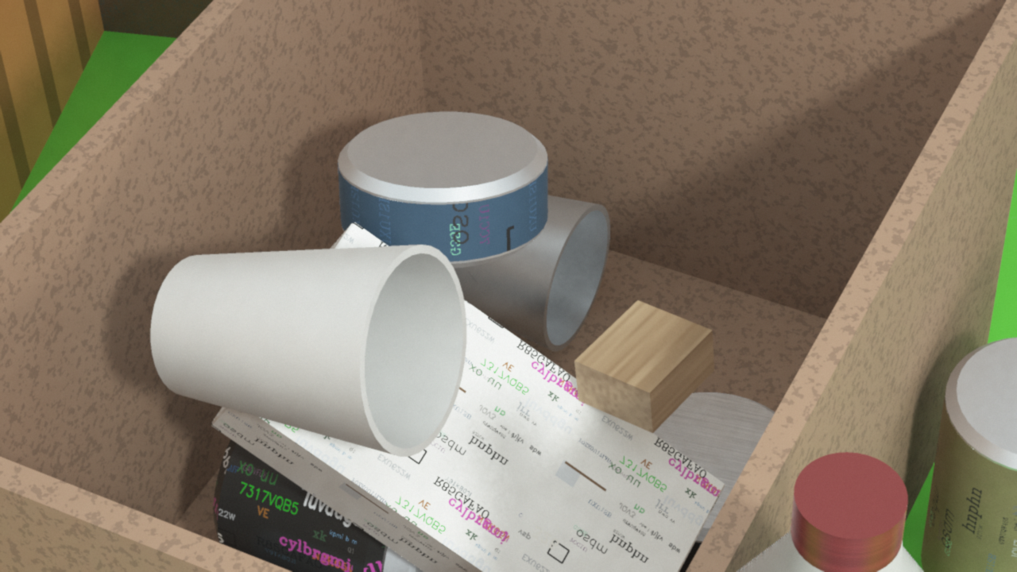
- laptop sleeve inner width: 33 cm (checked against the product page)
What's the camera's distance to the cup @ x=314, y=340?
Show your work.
Real size ≈ 11.4 cm
Edge pixels: (152, 350), (465, 350)
Size in the image = 465 - 152 = 313 px
Focal length ≈ 2250 px
Distance from the camera = focal length * real size / size in the image = 2250 * 11.4 / 313 = 81.9 cm
